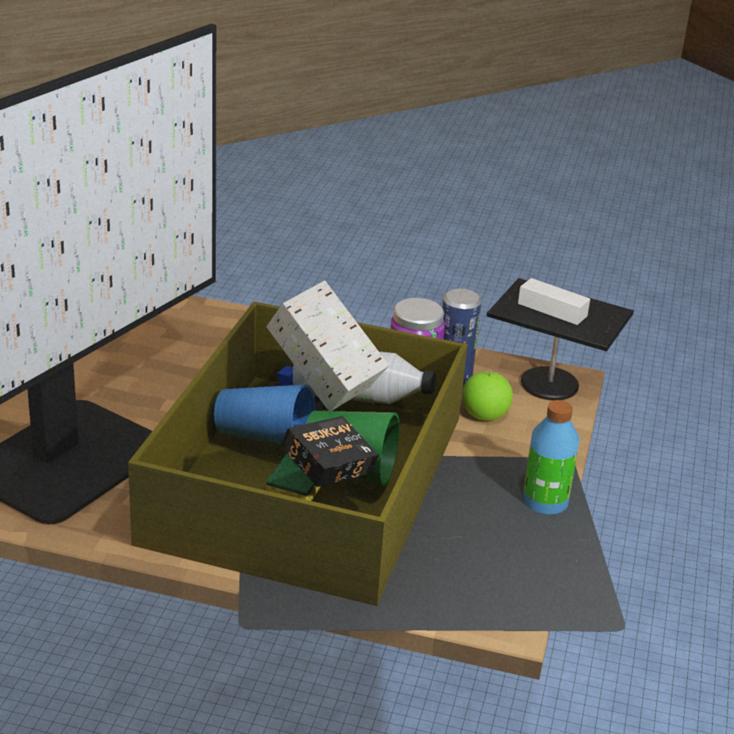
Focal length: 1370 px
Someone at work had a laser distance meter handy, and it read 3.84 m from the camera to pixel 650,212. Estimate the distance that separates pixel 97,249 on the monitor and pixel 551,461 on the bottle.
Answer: Pixel 97,249 on the monitor and pixel 551,461 on the bottle are 0.57 m apart.
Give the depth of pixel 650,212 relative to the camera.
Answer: The z-distance from the camera to pixel 650,212 is 3.84 m.
